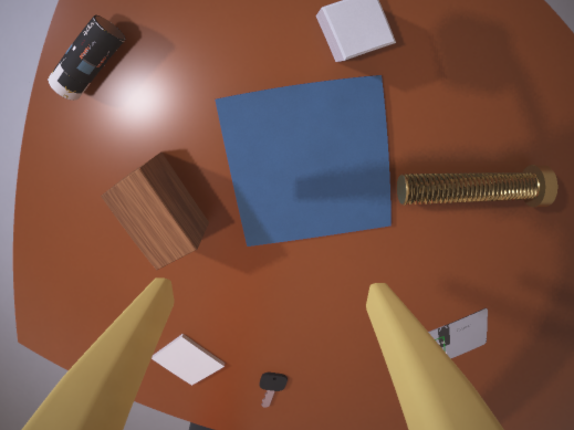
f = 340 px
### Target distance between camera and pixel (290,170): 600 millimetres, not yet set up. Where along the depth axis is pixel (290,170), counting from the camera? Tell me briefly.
Pixel (290,170) is at a depth of 209 millimetres.

